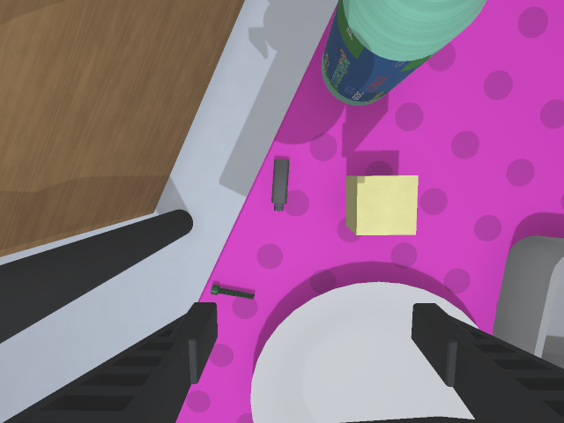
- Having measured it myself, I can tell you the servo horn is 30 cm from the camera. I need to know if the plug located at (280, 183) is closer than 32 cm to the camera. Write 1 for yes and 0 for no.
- 1
